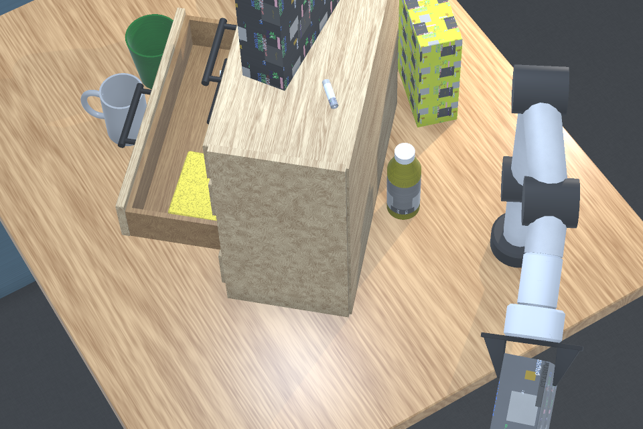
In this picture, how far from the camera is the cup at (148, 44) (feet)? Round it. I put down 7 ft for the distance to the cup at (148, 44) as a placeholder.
9 ft
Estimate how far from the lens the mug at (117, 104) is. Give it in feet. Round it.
9 ft
